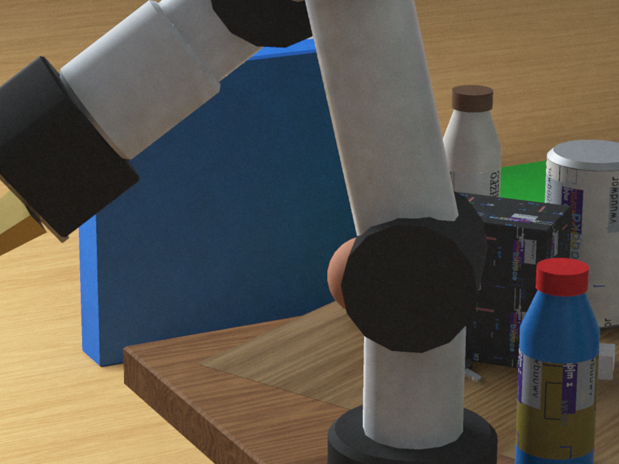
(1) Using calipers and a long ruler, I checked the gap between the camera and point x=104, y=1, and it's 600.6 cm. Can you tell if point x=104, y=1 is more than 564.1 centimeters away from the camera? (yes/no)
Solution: yes
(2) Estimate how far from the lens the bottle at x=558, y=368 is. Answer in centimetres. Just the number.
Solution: 137
